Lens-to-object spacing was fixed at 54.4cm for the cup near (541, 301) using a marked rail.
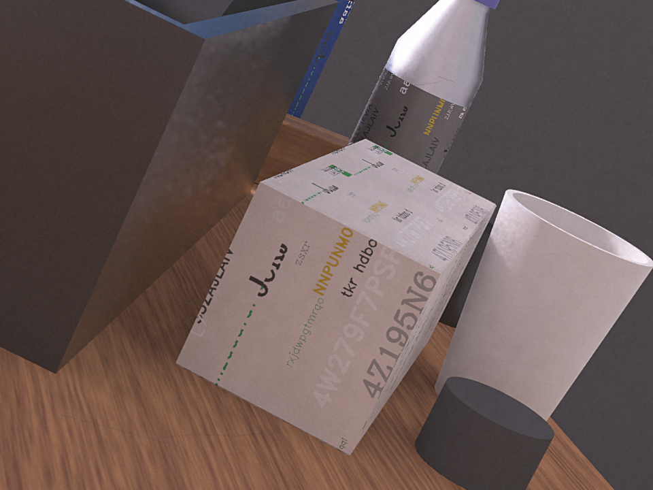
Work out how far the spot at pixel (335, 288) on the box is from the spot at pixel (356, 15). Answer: 217.8cm
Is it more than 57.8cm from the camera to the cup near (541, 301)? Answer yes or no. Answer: no
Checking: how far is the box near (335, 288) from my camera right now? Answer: 46.2cm
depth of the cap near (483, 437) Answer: 48.5cm
